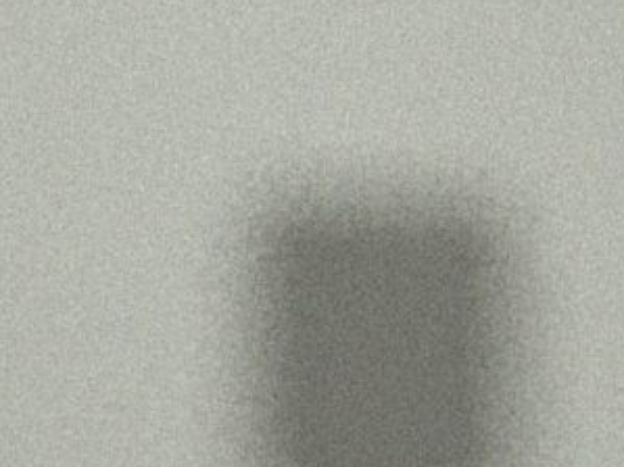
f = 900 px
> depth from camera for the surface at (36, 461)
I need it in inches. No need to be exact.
Somewhere near 4 inches.
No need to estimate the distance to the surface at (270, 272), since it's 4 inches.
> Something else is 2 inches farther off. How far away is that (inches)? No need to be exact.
That would be 6 inches.
